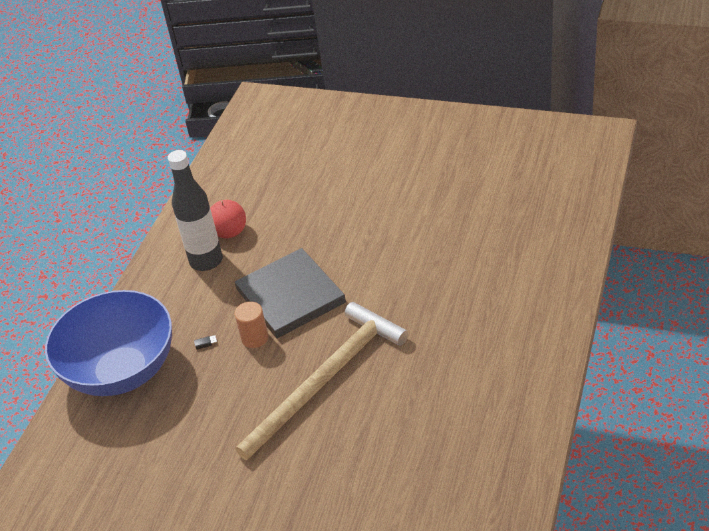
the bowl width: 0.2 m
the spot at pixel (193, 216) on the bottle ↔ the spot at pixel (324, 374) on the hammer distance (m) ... 0.4
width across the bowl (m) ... 0.2
